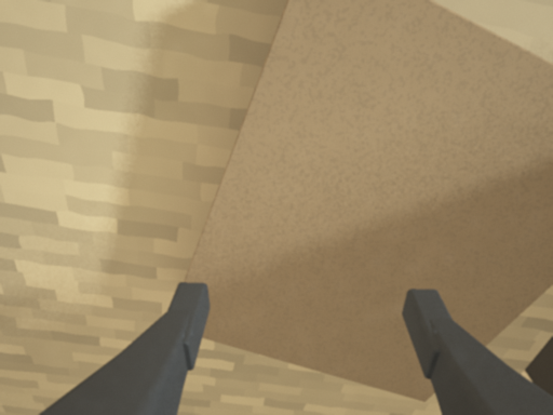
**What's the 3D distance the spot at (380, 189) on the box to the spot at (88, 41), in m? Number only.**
0.186

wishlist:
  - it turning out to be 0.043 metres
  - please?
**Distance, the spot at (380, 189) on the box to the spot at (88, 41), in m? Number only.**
0.186

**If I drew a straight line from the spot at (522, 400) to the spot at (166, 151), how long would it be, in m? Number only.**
0.215

